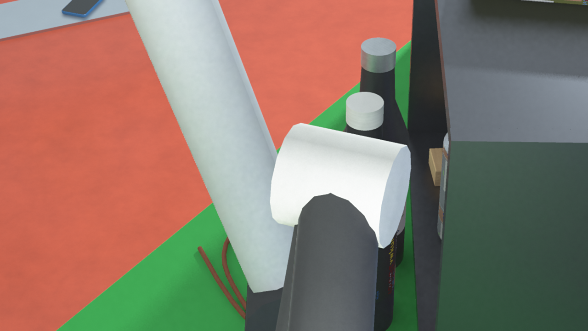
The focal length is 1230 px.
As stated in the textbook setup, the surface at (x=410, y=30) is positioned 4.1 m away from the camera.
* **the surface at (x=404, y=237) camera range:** 1.568 m
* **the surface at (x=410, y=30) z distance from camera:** 4.1 m
